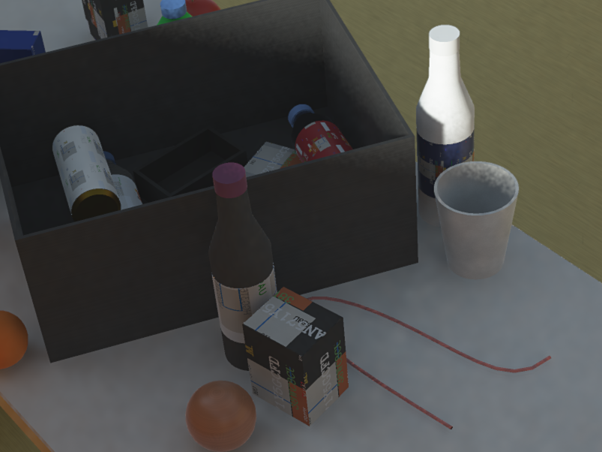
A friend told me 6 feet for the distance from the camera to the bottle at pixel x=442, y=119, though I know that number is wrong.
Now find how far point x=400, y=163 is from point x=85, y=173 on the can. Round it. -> roughly 1 foot
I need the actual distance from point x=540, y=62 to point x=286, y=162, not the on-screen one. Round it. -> roughly 6 feet
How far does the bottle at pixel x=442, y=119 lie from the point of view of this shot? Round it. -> roughly 5 feet
